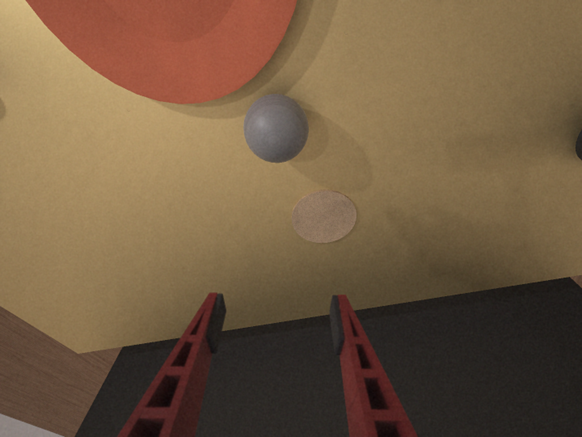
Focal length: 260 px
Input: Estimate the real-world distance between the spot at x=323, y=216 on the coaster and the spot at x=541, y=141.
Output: About 0.27 m
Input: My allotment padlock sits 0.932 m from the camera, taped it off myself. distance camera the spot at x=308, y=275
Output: About 0.449 m
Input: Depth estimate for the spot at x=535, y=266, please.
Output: About 0.429 m
